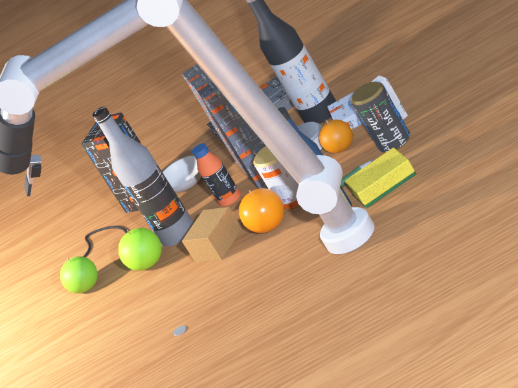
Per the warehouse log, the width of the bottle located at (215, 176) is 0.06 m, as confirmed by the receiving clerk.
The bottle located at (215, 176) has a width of 0.06 m.
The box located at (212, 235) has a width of 0.11 m.
